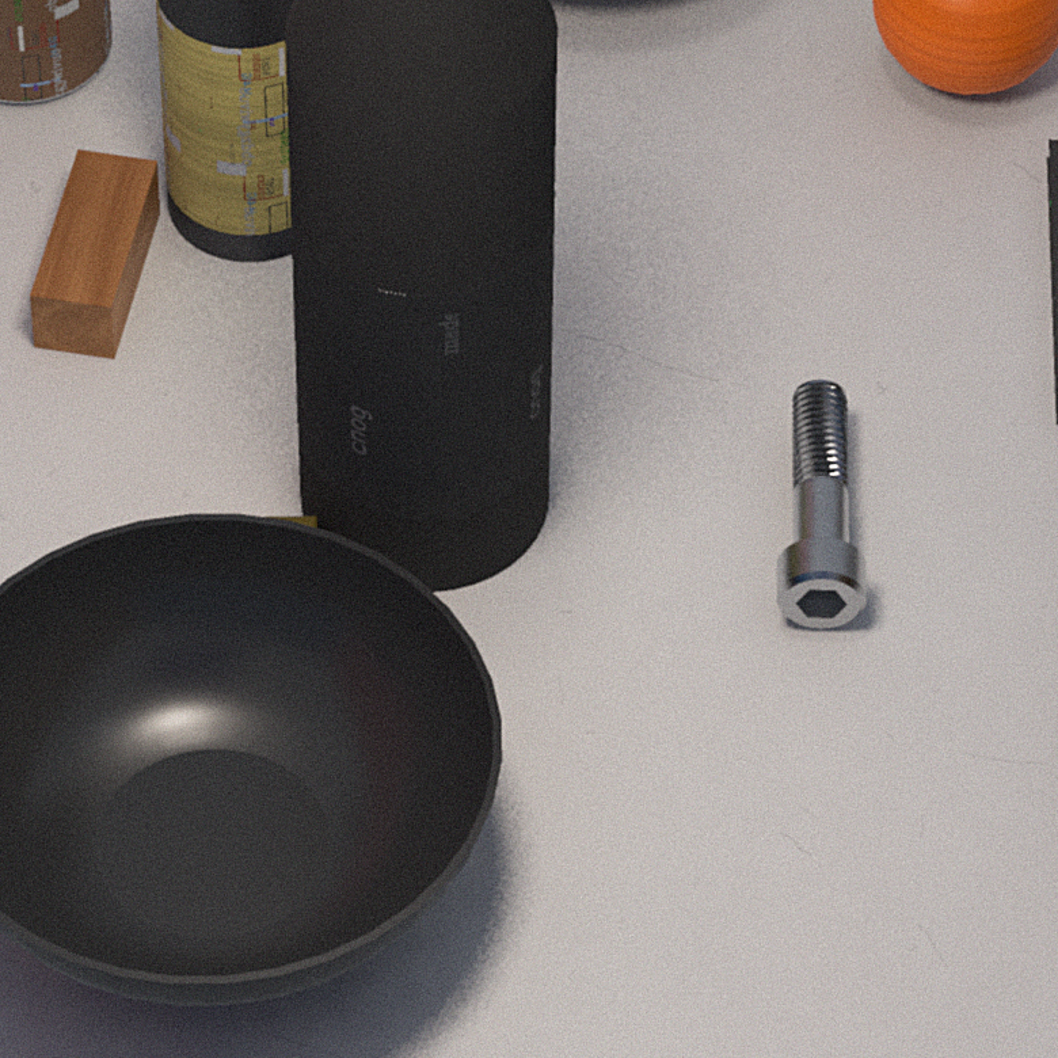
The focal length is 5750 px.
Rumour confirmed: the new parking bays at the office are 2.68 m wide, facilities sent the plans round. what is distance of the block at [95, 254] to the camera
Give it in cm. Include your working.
Actual size ≈ 7.8 cm
Edge pixels: (64, 352), (125, 156)
Apparent size = √((125 − 64)² + (352 − 156)²) = 205 px
Depth = focal length × actual size / apparent size = 5750 × 7.8 / 205 = 218.8 cm
